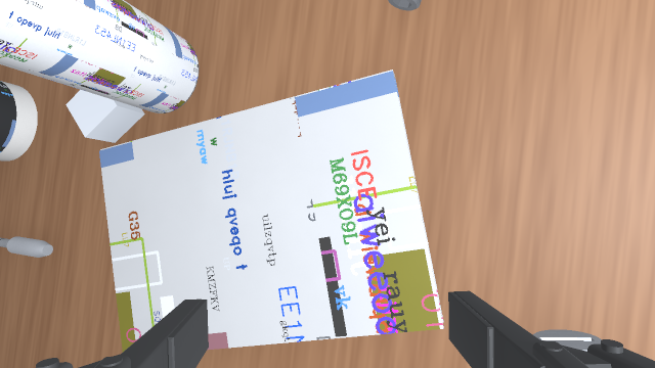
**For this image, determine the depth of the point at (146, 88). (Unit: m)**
0.218 metres.

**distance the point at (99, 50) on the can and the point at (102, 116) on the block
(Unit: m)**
0.075 metres.

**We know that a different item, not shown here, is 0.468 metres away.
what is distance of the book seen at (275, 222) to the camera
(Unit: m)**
0.221 metres.

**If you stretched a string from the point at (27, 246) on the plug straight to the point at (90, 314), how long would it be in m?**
0.066 metres.

